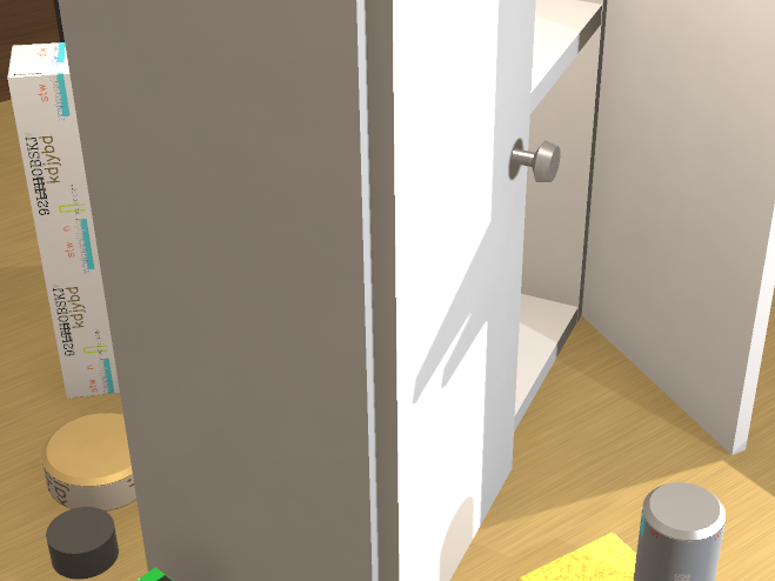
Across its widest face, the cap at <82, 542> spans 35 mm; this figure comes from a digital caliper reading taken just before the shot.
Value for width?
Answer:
The true width of the cap at <82, 542> is 35 mm.
